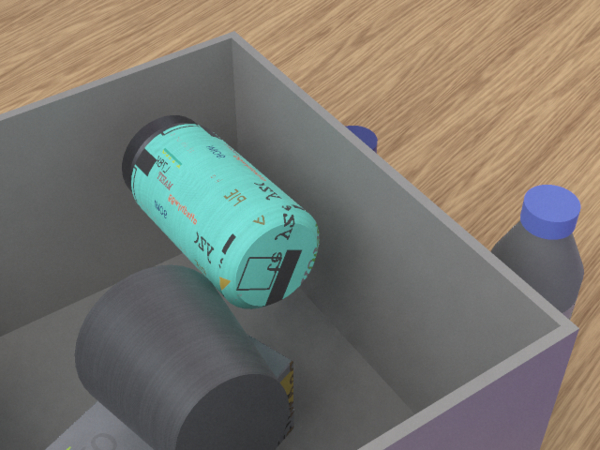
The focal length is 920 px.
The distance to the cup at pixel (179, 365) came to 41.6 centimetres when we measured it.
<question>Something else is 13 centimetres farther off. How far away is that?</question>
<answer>54.6 centimetres</answer>
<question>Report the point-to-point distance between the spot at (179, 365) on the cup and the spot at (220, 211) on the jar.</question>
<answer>9.6 centimetres</answer>
